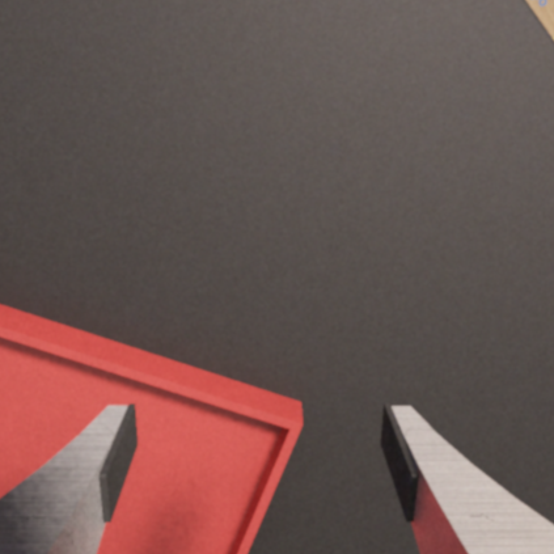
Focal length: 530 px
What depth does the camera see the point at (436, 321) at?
226 mm
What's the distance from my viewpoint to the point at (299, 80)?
195 mm
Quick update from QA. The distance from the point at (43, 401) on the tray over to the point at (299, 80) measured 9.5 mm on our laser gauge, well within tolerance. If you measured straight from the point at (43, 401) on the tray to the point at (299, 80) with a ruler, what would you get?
About 175 mm, going by the photo. Is 9.5 mm a typo?
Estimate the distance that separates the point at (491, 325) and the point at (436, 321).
24 mm
